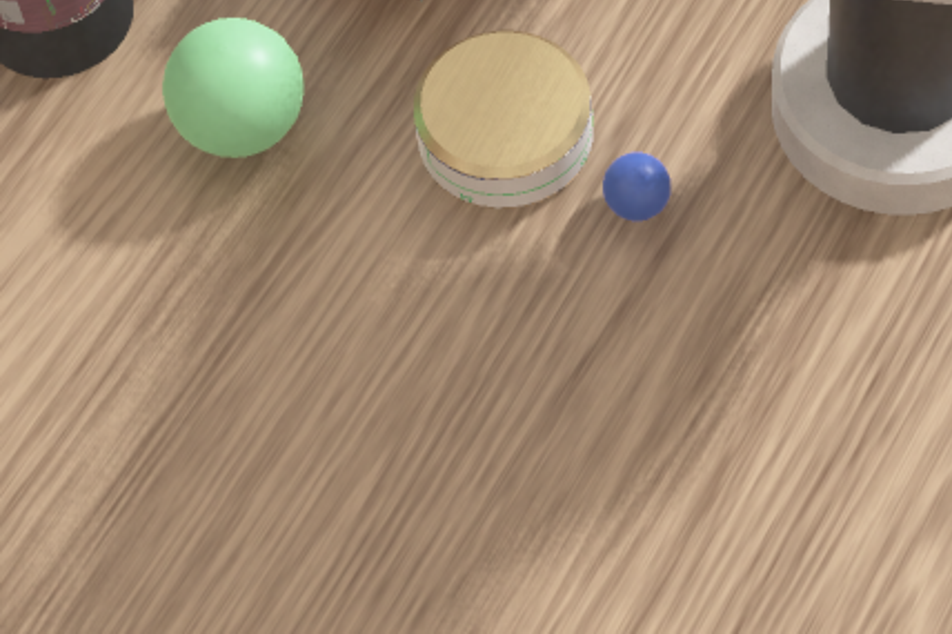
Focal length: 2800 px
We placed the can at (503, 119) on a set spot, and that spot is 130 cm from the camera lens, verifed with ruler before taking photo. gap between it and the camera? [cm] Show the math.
Depth = 130.0 cm (given)
So the depth is 130.0 cm.
